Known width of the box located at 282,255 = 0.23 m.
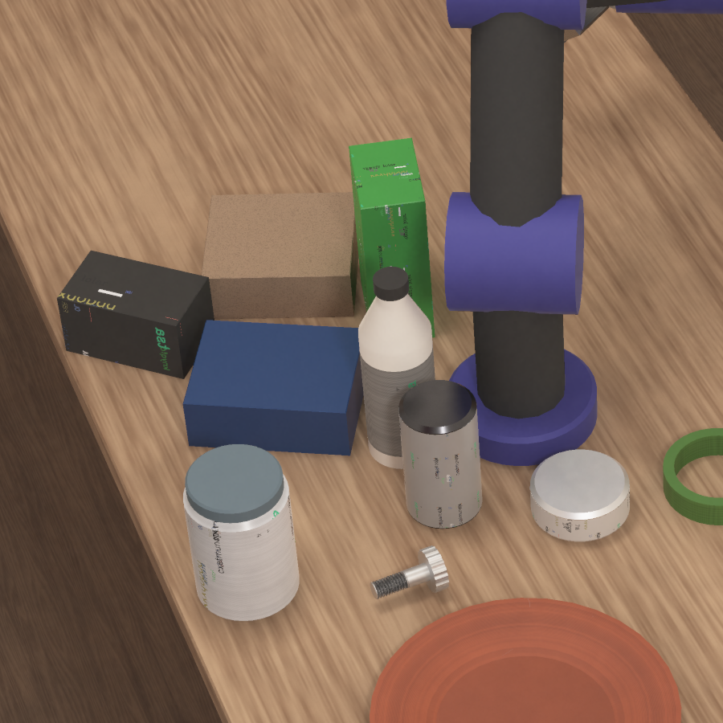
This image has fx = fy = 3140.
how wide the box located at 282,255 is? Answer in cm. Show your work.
Actual size ≈ 23.0 cm (given)
Answer: 23.0 cm
